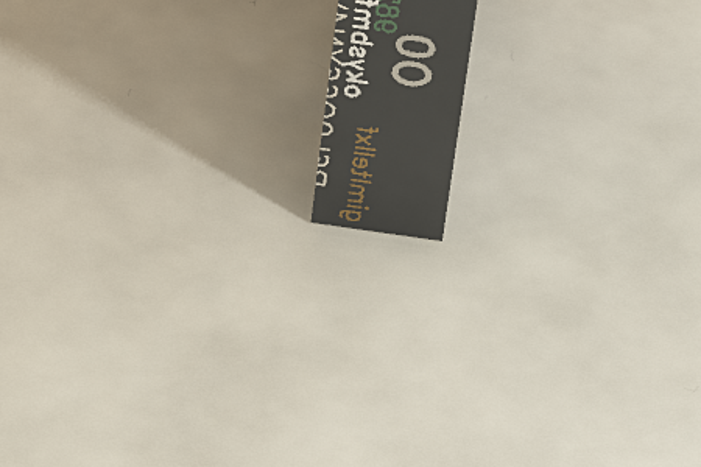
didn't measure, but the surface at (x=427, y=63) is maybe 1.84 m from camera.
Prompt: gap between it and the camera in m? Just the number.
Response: 2.03

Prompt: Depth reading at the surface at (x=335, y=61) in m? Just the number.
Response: 2.03

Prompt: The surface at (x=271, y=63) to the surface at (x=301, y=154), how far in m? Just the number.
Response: 0.06

